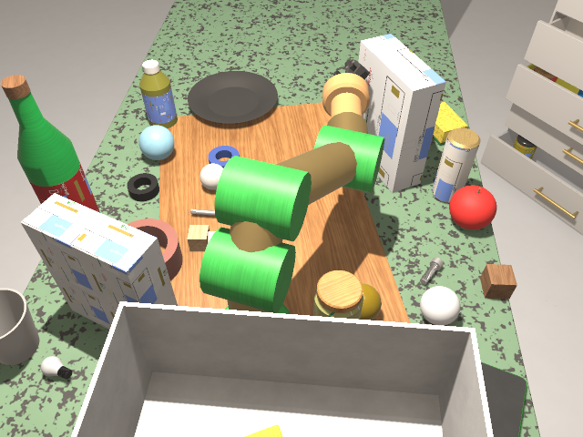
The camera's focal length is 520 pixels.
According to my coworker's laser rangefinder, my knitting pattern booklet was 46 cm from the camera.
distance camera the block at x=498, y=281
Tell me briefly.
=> That's 77 cm.
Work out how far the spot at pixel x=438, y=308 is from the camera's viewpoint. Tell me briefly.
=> Its depth is about 73 cm.
